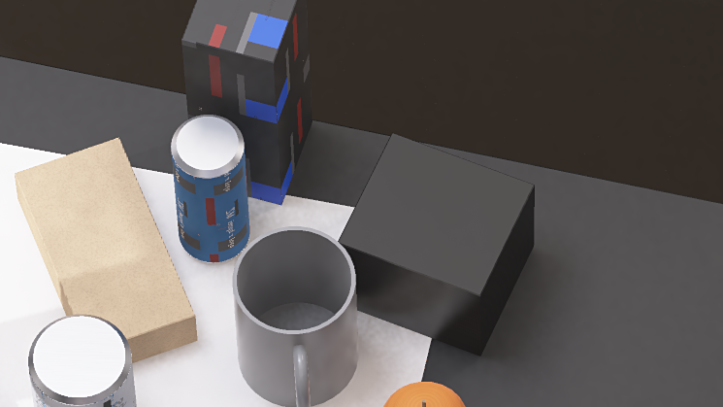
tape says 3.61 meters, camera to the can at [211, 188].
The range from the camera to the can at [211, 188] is 3.61 meters.
